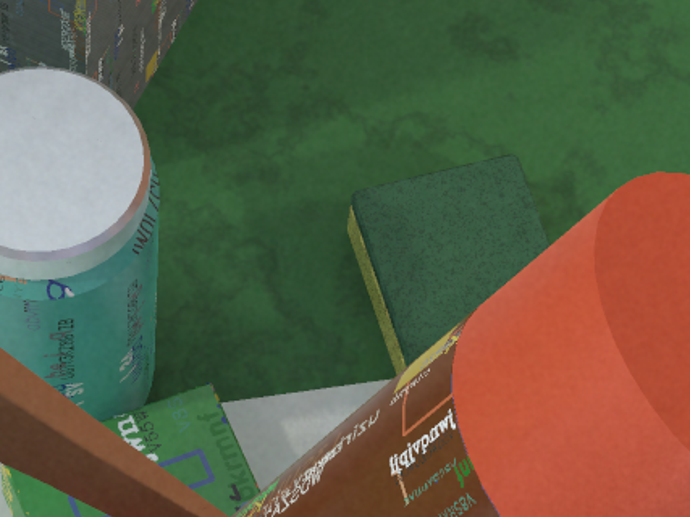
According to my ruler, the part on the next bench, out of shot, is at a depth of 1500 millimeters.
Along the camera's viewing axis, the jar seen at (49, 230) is 916 millimeters out.
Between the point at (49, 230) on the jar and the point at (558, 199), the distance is 227 millimeters.
